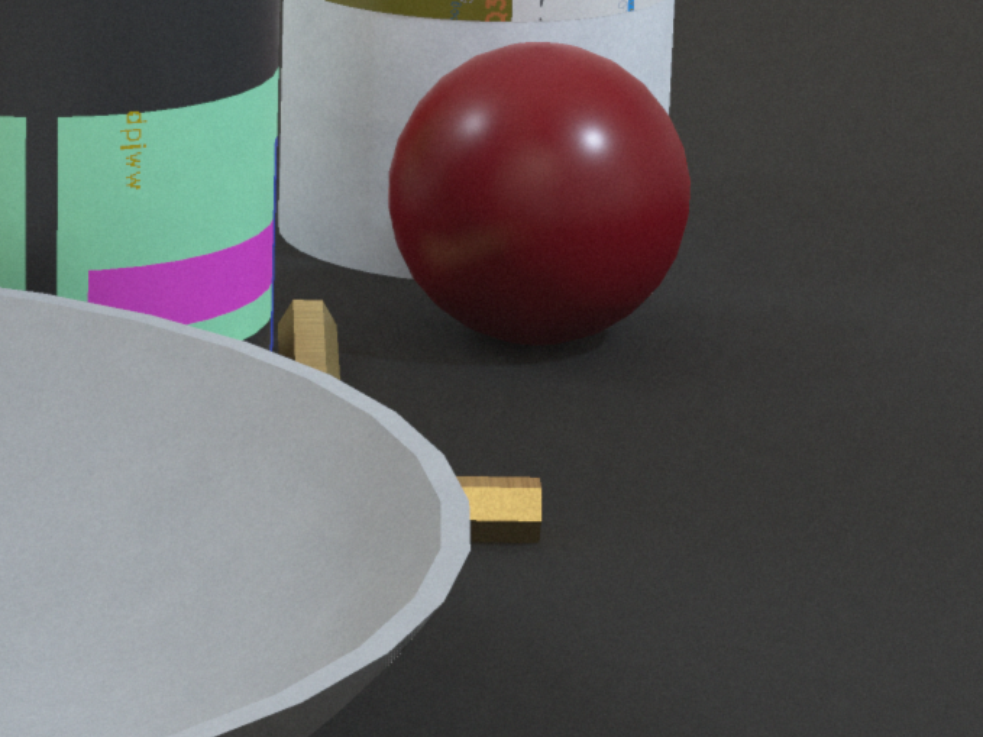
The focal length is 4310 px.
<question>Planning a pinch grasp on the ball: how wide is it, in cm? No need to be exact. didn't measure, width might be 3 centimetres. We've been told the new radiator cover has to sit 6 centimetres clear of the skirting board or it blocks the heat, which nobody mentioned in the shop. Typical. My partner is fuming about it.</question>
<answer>4 centimetres</answer>
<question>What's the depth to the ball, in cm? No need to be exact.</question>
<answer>59 centimetres</answer>
